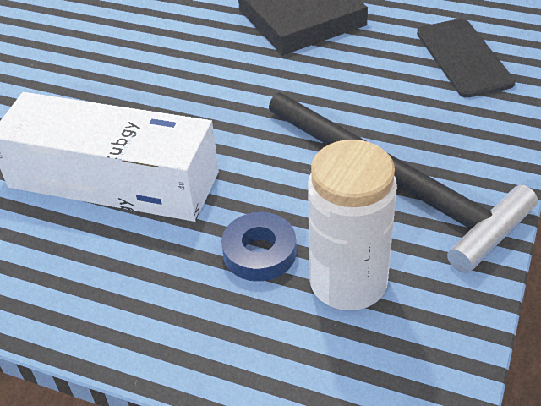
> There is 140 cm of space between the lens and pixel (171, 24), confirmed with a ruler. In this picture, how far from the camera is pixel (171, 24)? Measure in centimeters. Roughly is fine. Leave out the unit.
140
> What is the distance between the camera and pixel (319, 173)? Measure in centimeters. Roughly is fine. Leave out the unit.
84
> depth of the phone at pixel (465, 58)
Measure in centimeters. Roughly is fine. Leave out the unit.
127
